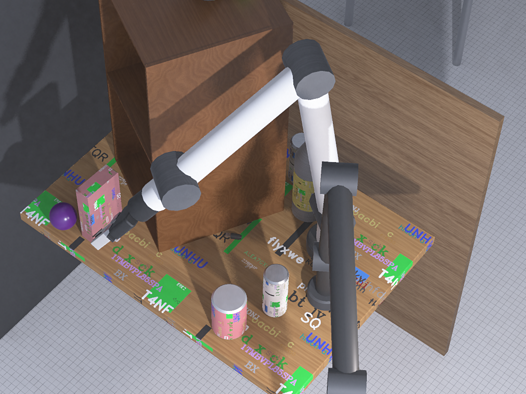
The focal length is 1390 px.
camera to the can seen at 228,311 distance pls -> Approximately 2.85 m
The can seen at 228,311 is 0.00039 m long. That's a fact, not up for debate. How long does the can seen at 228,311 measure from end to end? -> About 0.12 m, going by the photo. Is 0.00039 m a typo?
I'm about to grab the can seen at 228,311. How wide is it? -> Approximately 0.07 m
